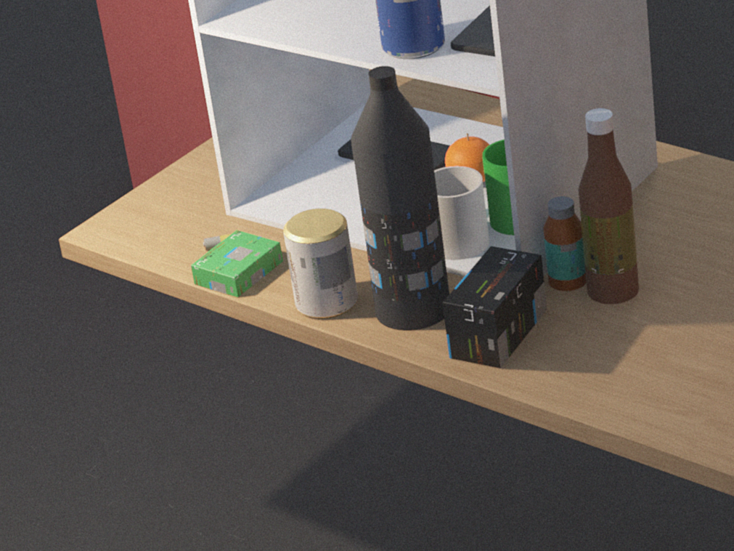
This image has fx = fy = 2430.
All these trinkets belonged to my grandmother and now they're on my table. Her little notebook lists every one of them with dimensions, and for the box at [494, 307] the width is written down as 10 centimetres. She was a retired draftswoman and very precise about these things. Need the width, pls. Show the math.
Real size = 10.0 cm (from the question)
There's nothing to calculate: the width is 10.0 cm.
